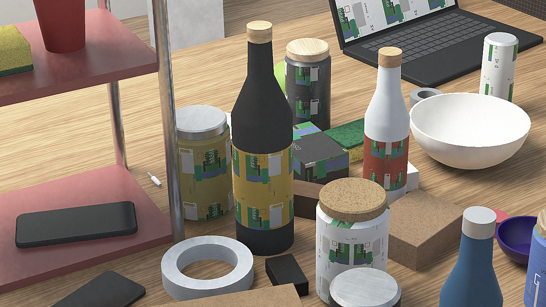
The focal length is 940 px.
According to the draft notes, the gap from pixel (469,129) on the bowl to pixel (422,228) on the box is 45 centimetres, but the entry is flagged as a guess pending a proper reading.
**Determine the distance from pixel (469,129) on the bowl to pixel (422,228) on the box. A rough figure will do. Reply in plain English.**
Around 33 centimetres, point to point.

